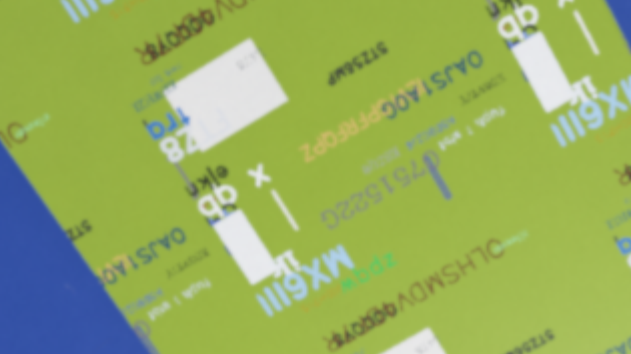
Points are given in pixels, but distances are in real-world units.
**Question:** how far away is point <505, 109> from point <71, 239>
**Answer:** 12.2 cm

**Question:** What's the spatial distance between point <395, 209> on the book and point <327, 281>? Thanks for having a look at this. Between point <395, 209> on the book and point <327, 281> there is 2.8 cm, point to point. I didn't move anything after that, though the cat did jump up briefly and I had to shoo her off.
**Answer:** 2.8 cm

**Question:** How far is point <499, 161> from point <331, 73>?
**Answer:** 5.1 cm

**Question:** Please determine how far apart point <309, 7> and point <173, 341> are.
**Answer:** 10.1 cm

